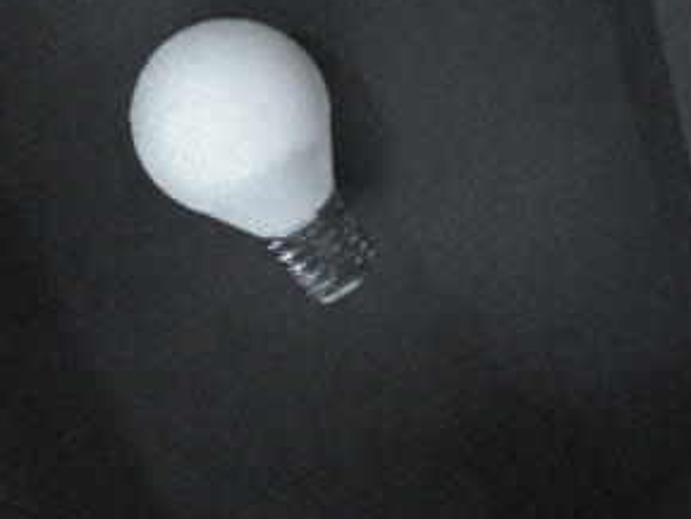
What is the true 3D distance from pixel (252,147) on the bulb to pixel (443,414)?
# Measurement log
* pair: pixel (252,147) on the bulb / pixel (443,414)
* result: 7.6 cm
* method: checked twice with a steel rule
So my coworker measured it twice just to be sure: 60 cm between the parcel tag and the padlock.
7.6 cm
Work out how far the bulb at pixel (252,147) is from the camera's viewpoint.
13.1 cm
